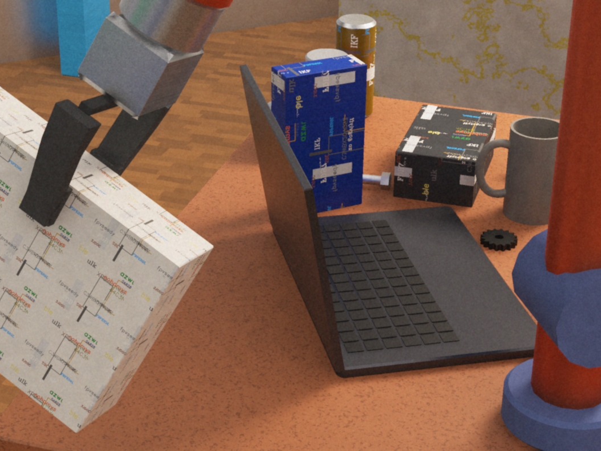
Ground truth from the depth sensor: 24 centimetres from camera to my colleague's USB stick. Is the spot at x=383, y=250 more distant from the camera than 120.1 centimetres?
yes
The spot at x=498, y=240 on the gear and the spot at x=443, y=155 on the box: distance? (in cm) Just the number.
13.6
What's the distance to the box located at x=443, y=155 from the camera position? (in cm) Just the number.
157.7
